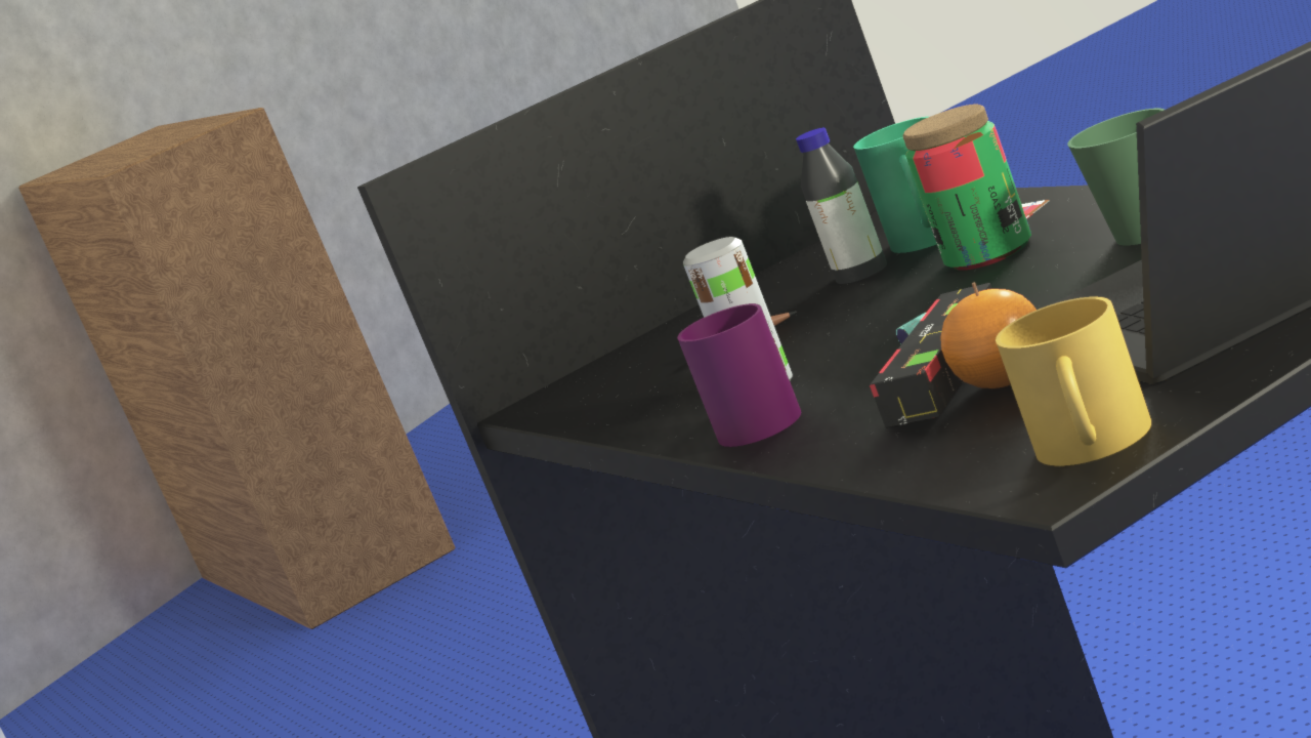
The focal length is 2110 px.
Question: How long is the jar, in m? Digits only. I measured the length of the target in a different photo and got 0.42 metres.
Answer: 0.14

